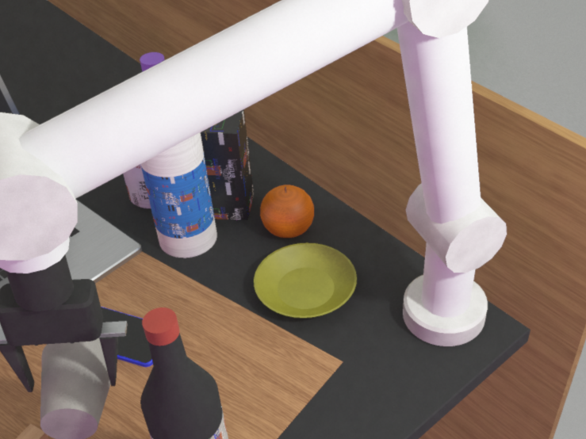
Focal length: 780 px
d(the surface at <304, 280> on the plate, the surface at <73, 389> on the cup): 40.7 cm
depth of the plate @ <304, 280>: 113.4 cm
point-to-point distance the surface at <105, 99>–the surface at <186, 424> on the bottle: 31 cm
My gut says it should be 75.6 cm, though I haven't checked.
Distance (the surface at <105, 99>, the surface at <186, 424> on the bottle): 31 cm
